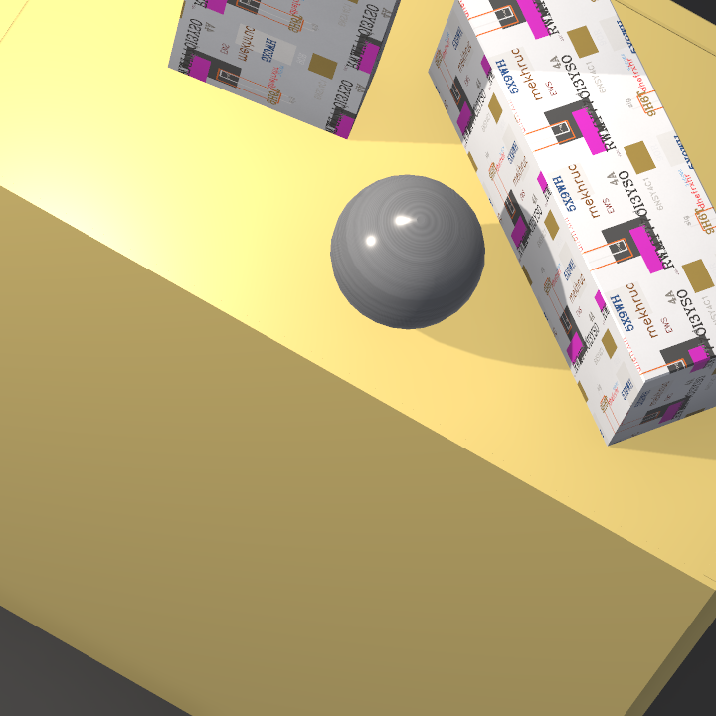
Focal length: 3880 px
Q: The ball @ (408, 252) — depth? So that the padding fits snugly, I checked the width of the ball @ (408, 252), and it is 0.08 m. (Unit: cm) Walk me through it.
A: Actual size = 8.0 cm (given)
Endpoints: (336, 228), (481, 276)
Size in pixels = sqrt((481 - 336)^2 + (276 - 228)^2) = 153 px
Distance from the camera = focal length * actual size / size in pixels = 3880 * 8.0 / 153 = 202.9 cm
